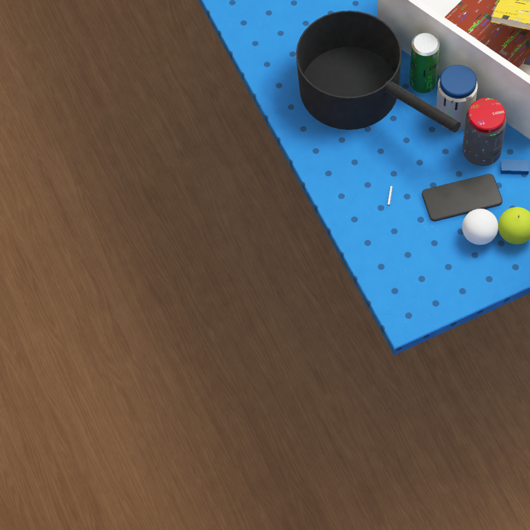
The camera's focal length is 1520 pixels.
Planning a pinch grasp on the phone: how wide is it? The true width of the phone is 0.07 meters.
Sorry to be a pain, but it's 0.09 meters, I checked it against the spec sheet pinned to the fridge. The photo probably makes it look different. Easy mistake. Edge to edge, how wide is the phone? Measured across, the phone comes to 0.09 meters.
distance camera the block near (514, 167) The distance between the lens and the block near (514, 167) is 3.95 meters.
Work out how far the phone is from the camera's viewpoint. The phone is at a depth of 3.92 meters.
